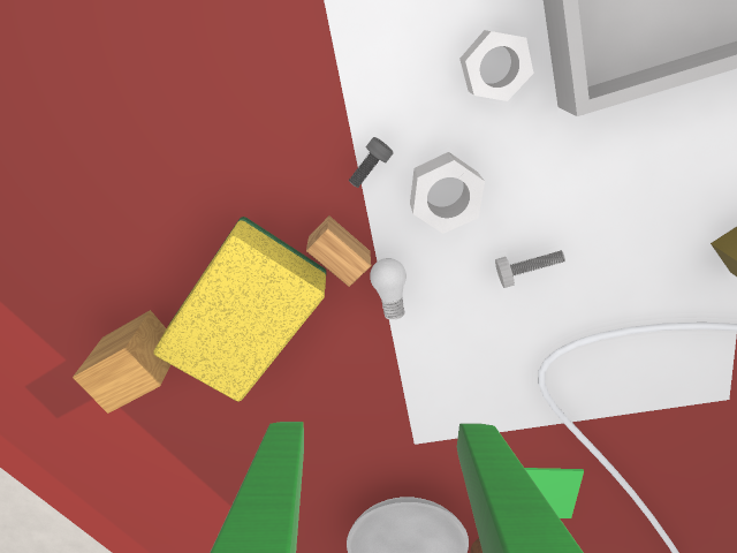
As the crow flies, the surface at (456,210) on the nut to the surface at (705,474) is 309 millimeters.
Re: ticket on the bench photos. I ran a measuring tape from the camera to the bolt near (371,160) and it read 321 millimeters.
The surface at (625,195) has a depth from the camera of 347 millimeters.
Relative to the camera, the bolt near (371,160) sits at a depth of 321 millimeters.
